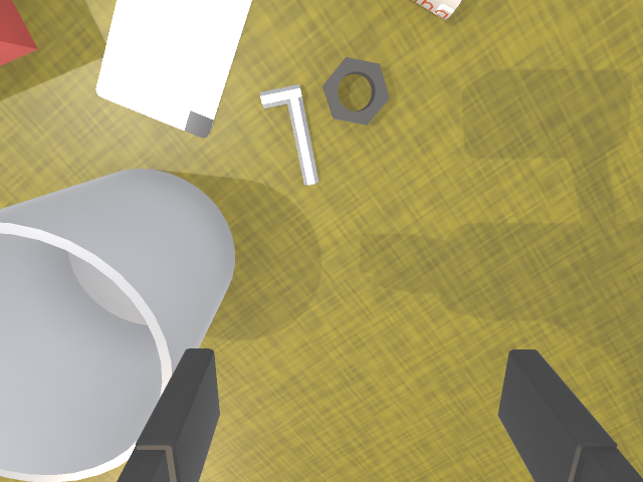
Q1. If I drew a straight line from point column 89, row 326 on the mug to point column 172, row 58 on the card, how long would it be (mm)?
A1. 134 millimetres

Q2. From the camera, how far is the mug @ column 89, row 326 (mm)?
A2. 205 millimetres

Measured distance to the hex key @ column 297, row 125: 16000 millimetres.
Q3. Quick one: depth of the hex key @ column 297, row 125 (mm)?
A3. About 192 millimetres, going by the photo. Is 16000 millimetres a typo?

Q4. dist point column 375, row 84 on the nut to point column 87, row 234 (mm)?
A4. 127 millimetres

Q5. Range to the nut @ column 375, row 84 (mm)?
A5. 180 millimetres

